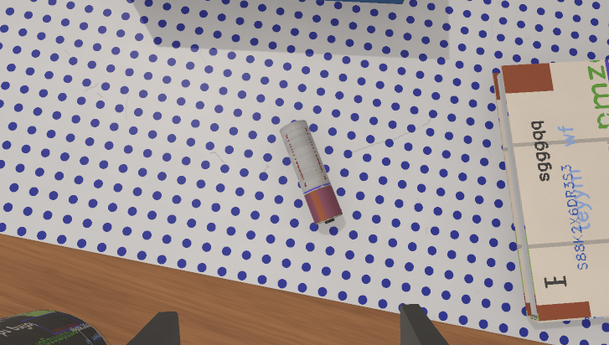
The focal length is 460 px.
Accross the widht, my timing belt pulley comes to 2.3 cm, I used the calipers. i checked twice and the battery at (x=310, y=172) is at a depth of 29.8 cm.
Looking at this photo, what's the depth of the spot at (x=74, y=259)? 30.6 cm.
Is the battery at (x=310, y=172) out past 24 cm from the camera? Yes.
